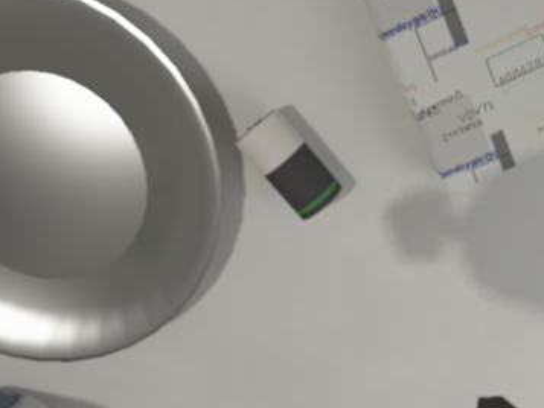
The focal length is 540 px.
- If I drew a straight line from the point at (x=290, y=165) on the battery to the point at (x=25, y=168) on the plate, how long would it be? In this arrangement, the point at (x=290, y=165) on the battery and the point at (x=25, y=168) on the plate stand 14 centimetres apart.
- 14 centimetres
